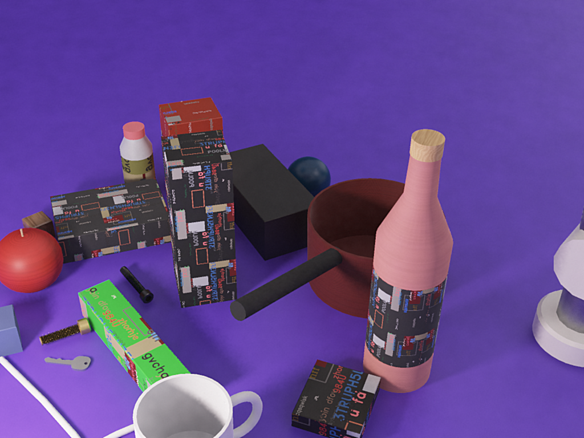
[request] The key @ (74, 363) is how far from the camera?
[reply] 869 mm
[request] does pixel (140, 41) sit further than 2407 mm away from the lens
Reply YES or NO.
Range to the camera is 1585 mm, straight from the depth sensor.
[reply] NO
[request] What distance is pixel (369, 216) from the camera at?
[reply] 1049 mm
